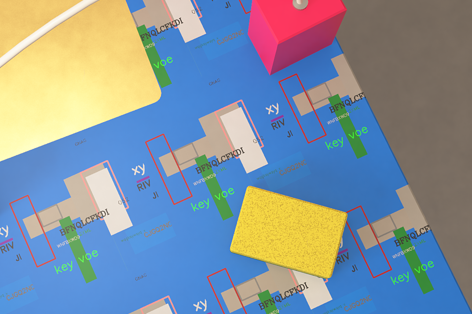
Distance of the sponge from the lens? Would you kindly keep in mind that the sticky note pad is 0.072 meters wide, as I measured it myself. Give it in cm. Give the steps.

Physical size ≈ 7.4 cm
Edge pixels: (279, 265), (298, 199)
Apparent size = √((298 - 279)² + (265 - 199)²) = 69 px
Focal length ≈ 1080 px
Depth = focal length · physical size / apparent size = 1080 · 7.4 / 69 = 115.8 cm
